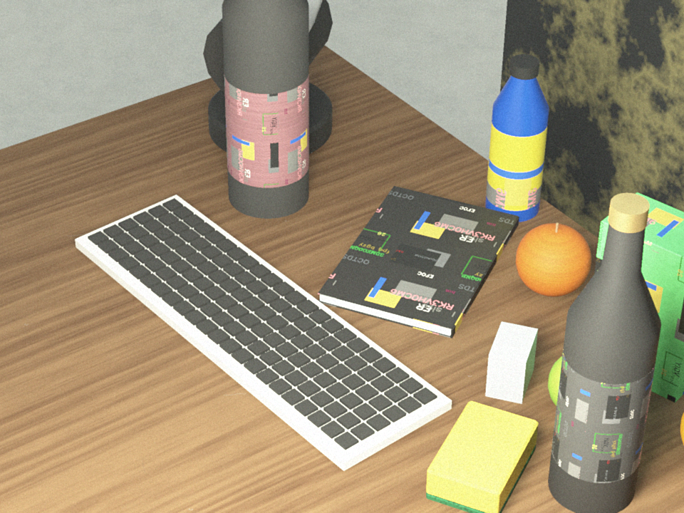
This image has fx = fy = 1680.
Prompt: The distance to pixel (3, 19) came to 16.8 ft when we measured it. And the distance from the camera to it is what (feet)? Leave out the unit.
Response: 16.8

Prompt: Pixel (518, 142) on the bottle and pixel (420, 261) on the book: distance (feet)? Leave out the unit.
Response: 0.7

